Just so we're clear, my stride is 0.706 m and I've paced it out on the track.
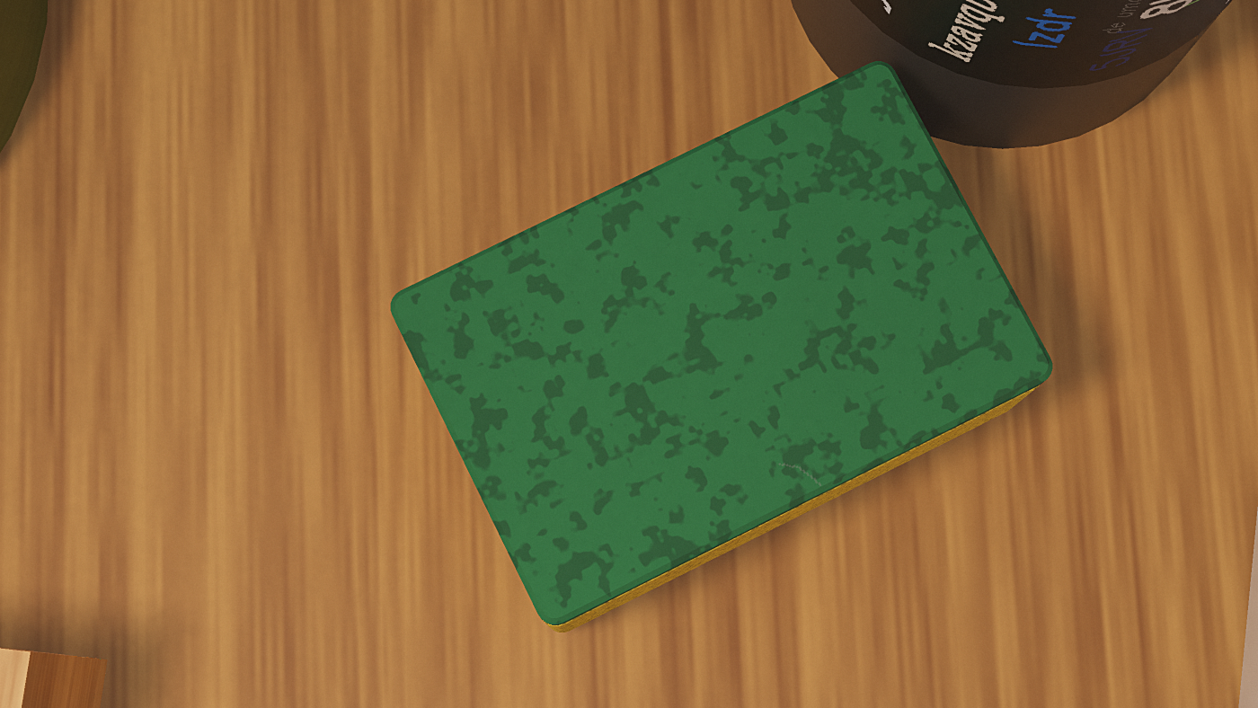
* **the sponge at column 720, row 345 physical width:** 0.067 m
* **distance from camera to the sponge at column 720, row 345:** 0.358 m
